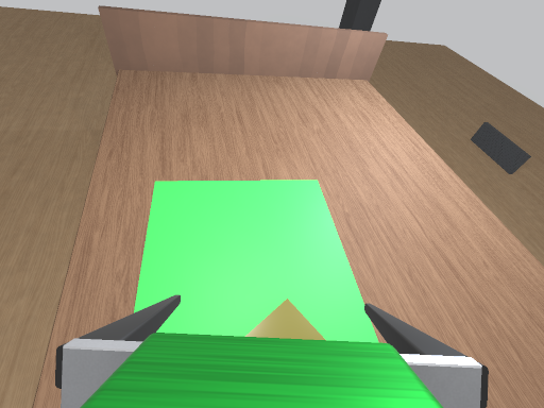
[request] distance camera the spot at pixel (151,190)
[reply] 0.549 metres
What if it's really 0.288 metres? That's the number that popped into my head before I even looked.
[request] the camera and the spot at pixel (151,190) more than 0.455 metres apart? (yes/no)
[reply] yes
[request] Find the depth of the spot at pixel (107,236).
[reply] 0.469 metres
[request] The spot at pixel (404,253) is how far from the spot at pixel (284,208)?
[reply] 0.252 metres
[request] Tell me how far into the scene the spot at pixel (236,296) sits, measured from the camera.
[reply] 0.432 metres
